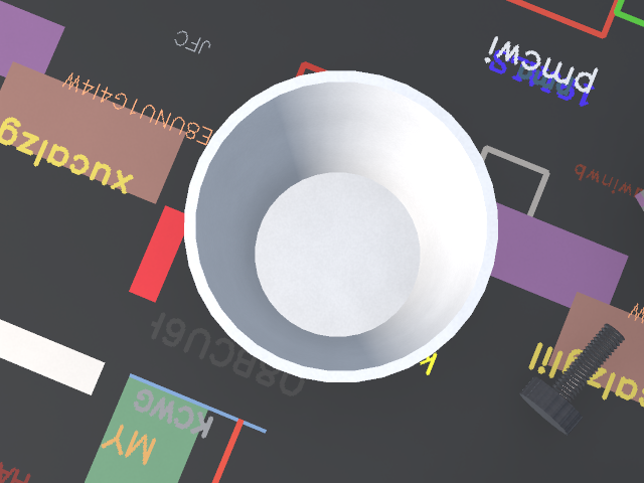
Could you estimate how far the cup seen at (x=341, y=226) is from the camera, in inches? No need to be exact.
about 19 inches
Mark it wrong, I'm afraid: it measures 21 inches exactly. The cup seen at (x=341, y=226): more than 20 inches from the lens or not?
yes
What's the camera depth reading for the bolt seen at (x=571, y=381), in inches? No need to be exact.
about 20 inches
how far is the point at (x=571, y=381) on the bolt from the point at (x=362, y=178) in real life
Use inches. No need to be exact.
about 4 inches
